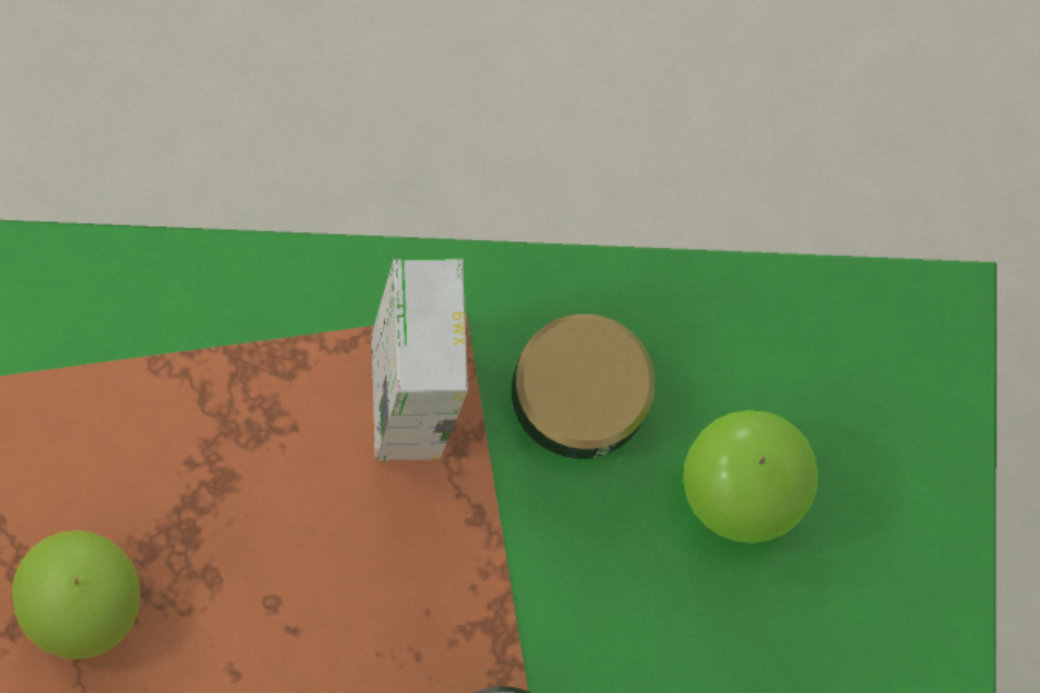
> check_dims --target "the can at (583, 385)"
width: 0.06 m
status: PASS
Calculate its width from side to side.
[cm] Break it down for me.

True span = 6.0 cm (from the question)
There's nothing to calculate: the width is 6.0 cm.
